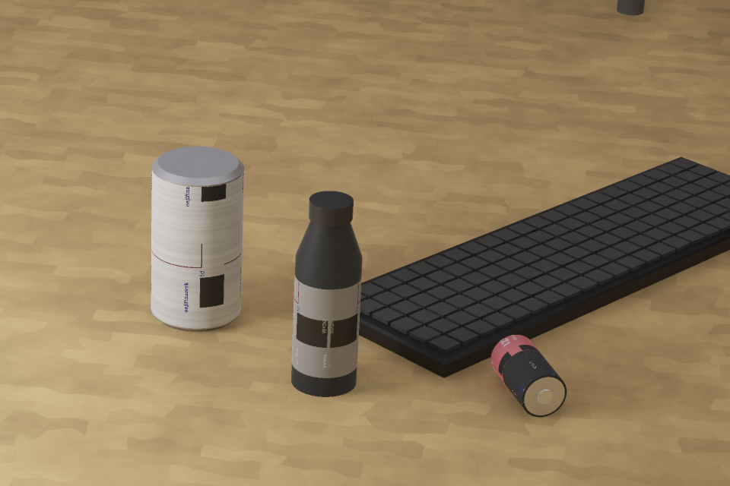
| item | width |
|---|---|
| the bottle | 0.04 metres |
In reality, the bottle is 0.04 metres wide.
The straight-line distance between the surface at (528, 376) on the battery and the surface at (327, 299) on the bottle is 0.13 metres.
